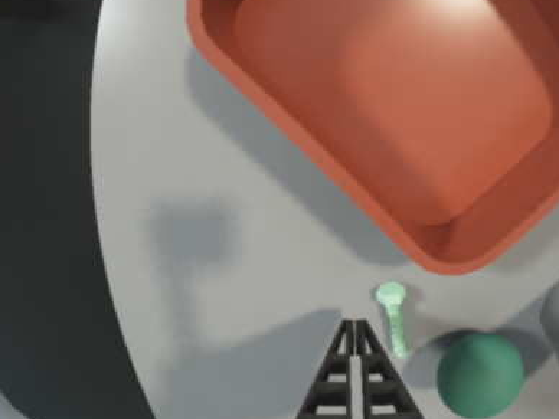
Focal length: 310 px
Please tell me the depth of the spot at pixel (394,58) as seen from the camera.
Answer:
10.7 centimetres
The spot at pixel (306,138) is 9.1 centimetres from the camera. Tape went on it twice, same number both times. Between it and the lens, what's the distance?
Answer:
9.1 centimetres
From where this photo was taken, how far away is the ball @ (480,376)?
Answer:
11.5 centimetres
